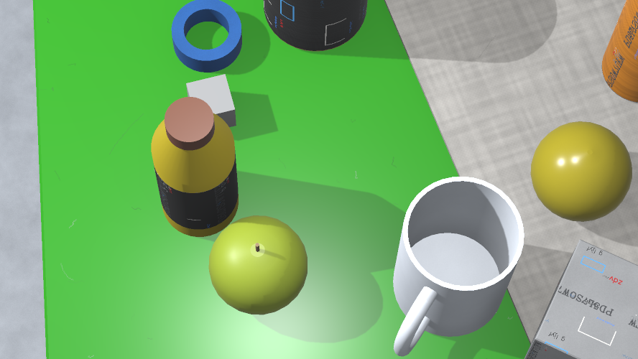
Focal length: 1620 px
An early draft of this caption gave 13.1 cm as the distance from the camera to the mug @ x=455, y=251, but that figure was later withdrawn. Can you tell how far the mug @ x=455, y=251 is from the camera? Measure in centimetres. 109cm
